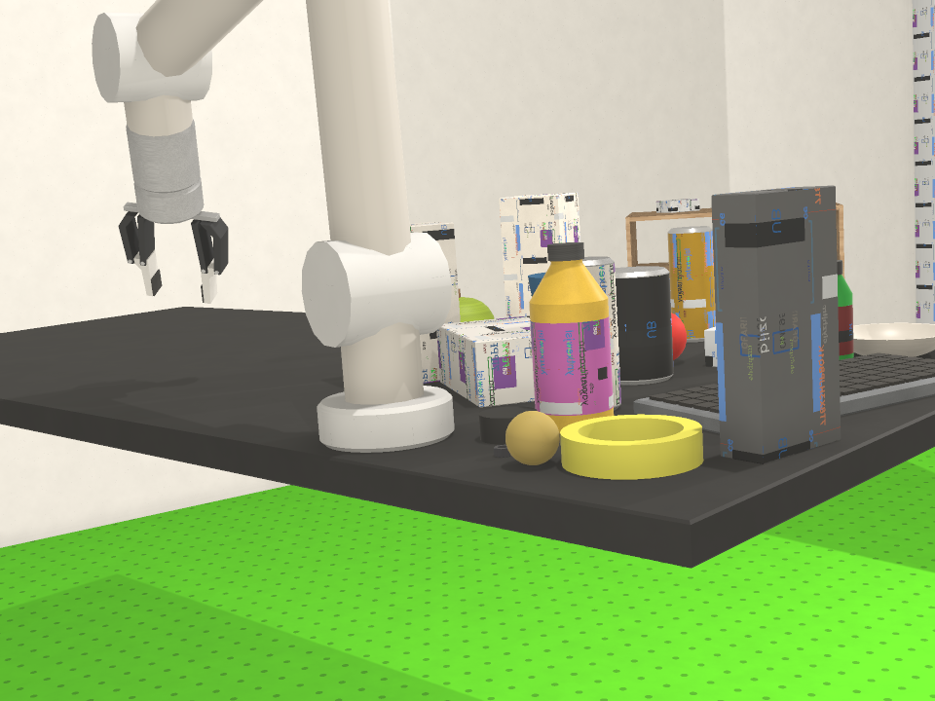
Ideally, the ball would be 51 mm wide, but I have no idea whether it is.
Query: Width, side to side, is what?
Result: Around 39 mm.
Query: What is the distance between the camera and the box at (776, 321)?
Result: Around 838 mm.
